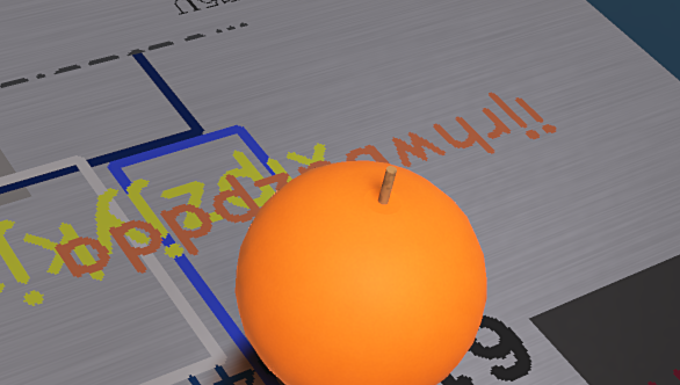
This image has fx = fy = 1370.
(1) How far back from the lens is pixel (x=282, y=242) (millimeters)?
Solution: 320 millimeters
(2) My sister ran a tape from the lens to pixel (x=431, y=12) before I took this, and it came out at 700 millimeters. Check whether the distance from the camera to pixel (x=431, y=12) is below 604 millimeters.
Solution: No
